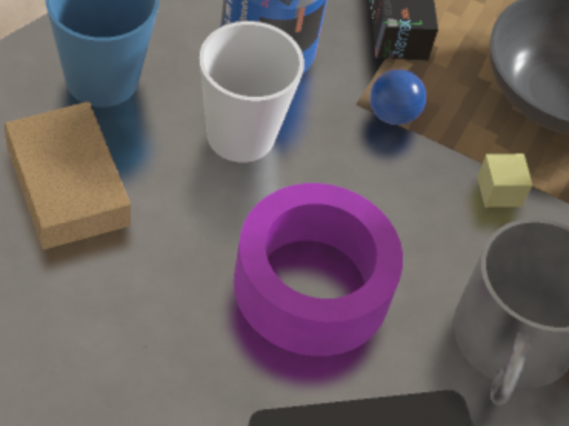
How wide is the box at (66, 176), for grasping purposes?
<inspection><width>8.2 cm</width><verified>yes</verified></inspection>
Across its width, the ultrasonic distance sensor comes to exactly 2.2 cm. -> 8.2 cm
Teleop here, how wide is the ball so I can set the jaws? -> 4.8 cm
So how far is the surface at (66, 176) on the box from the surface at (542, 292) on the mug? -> 40.5 cm
